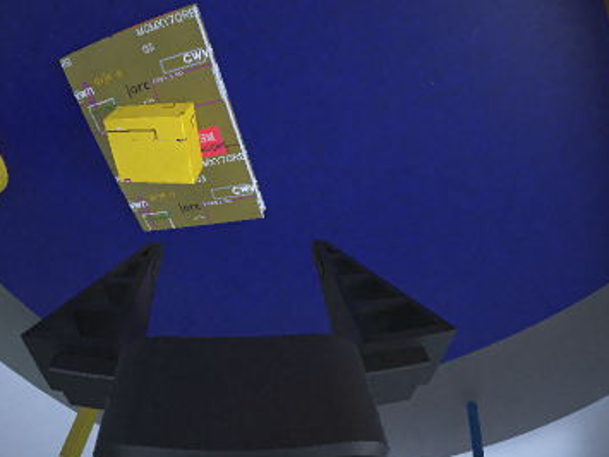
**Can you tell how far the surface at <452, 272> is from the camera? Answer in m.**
0.399 m.

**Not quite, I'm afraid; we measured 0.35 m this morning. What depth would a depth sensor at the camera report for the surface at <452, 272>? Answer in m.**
That's 0.35 m.

